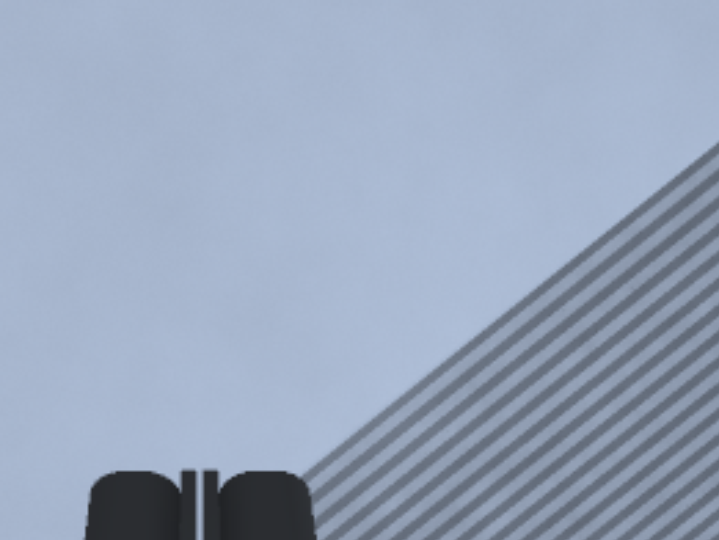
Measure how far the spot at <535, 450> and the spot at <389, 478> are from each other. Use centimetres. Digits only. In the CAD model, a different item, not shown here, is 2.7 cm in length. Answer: 20.4
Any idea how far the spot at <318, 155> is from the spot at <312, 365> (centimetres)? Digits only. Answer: 4.9
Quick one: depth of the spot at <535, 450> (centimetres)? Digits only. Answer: 131.8
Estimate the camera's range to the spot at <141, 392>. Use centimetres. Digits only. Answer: 20.6
